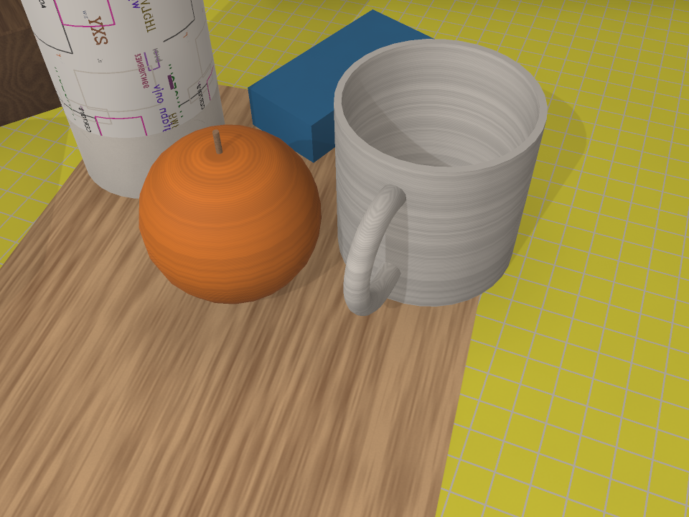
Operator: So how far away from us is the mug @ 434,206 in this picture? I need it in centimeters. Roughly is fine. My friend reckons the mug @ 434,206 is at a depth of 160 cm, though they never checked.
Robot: The depth is 27 cm.
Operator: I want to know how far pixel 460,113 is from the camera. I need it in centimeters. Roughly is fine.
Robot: 34 cm, roughly.
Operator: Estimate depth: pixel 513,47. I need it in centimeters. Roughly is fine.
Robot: The camera is 45 cm from pixel 513,47.
